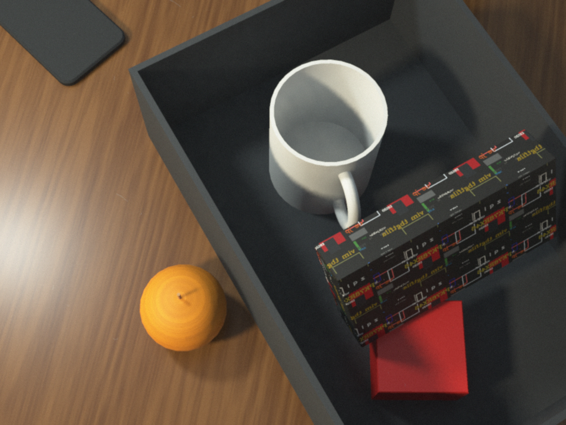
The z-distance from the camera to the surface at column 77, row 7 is 792 mm.
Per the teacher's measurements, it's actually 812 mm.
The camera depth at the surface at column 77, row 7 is 812 mm.
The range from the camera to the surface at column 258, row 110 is 784 mm.
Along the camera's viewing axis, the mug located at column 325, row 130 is 774 mm out.
